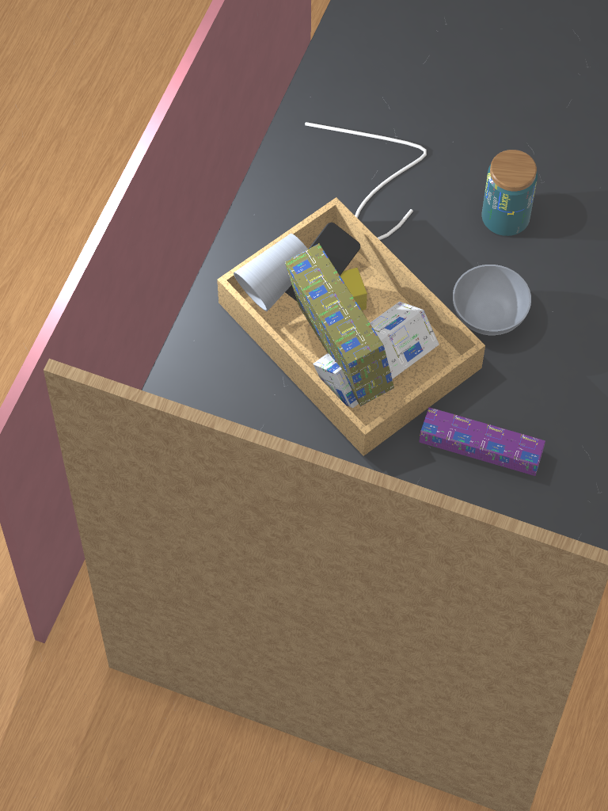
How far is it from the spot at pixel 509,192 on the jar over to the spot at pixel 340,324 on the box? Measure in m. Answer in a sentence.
The straight-line distance between the spot at pixel 509,192 on the jar and the spot at pixel 340,324 on the box is 0.42 m.

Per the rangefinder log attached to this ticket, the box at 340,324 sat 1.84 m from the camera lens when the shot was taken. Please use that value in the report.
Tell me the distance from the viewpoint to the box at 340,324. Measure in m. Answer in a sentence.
Relative to the camera, the box at 340,324 sits at a depth of 1.84 m.

